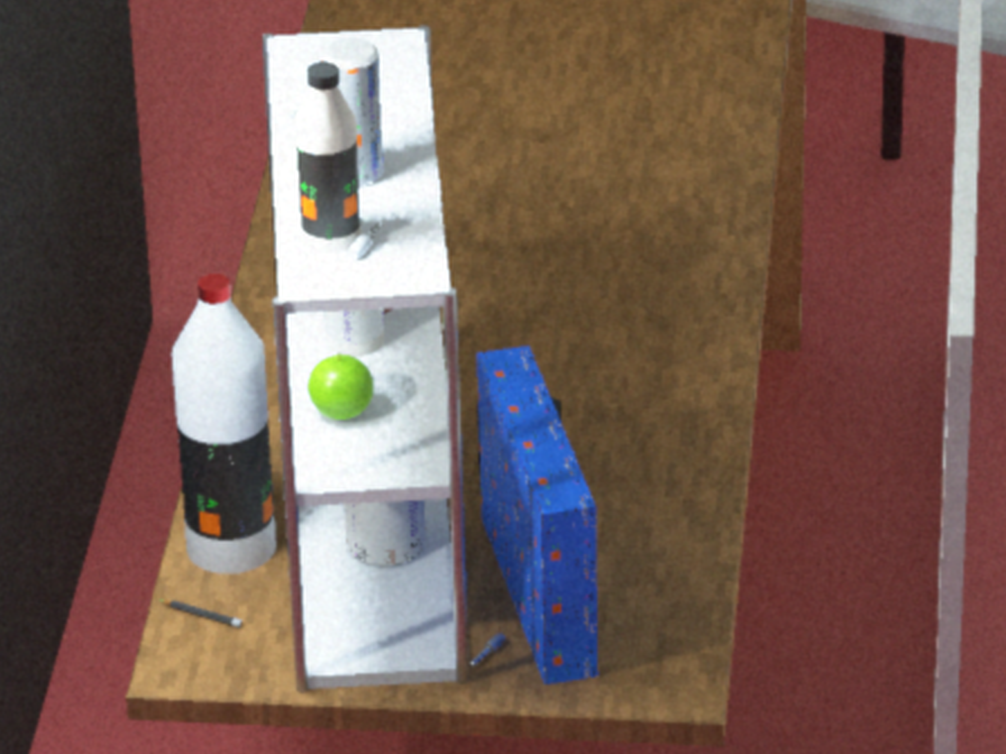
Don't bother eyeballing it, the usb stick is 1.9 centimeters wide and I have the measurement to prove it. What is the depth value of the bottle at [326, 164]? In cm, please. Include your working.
Actual size ≈ 5.2 cm
Edge pixels: (298, 158), (356, 155)
Size in the image = √((356 − 298)² + (158 − 155)²) = 58 px
Focal length ≈ 4730 px
Distance from the camera = focal length × actual size / size in the image = 4730 × 5.2 / 58 = 424.1 cm
